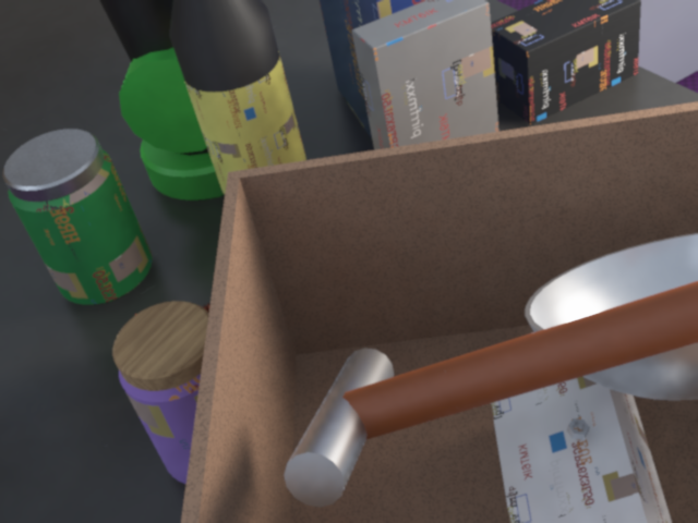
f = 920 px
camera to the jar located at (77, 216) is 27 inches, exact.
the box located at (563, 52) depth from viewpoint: 31 inches
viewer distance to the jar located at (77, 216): 27 inches
